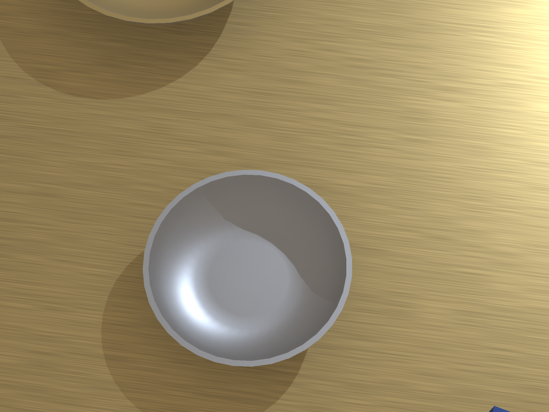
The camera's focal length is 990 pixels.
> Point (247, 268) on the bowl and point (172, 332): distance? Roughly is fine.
The straight-line distance between point (247, 268) on the bowl and point (172, 332) is 6 cm.
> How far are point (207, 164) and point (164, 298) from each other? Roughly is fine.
From point (207, 164) to point (164, 298) it is 9 cm.
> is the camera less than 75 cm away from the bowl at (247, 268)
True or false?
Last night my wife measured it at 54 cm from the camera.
True.
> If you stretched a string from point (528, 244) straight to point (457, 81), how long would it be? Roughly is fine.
Measured point to point, point (528, 244) and point (457, 81) are 11 cm apart.
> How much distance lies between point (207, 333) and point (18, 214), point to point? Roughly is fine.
Measured in 3D, the distance from point (207, 333) to point (18, 214) is 13 cm.
